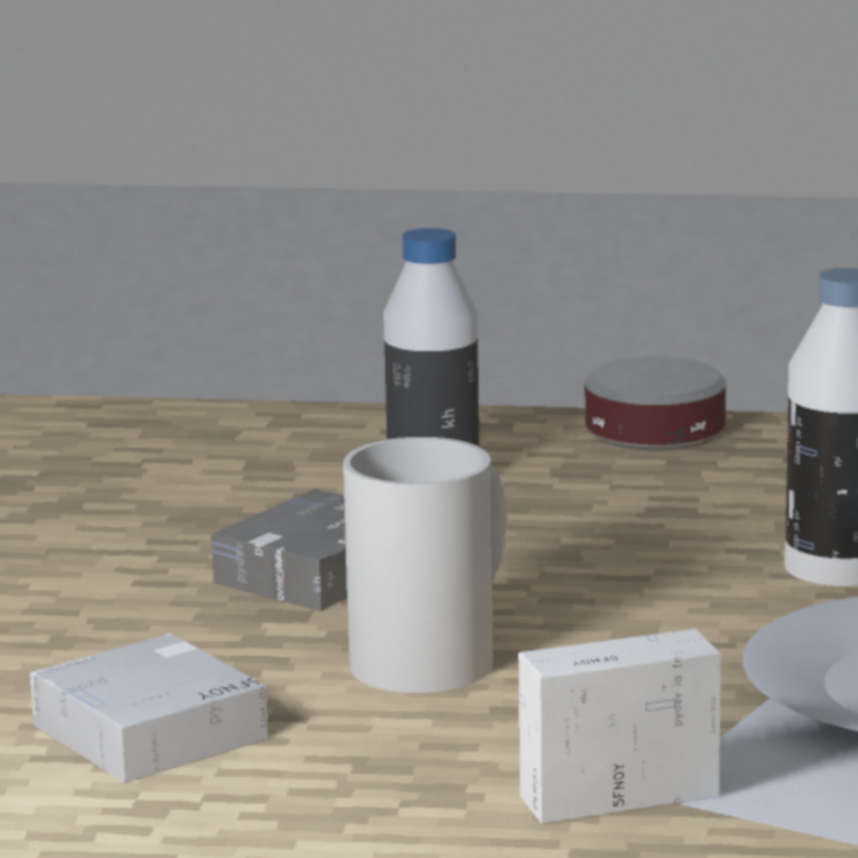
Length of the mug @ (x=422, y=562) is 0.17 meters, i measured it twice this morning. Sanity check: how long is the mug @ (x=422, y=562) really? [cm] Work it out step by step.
True size ~ 17.0 cm (from the question)
No estimate is needed, so the answer is 17.0 cm.
